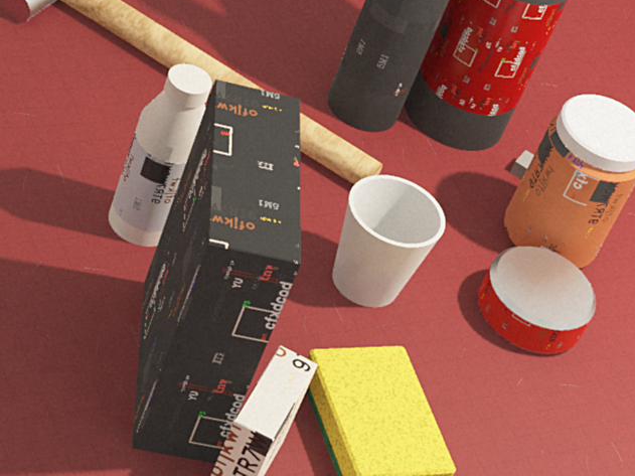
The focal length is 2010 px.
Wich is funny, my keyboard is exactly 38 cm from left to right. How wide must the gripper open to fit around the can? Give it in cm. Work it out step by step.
Depth ≈ 149.2 cm
Edge pixels: (486, 275), (586, 325)
Apparent size = √((586 - 486)² + (325 - 275)²) = 112 px
Real size = depth · apparent size / focal length = 149.2 · 112 / 2010 = 8.3 cm
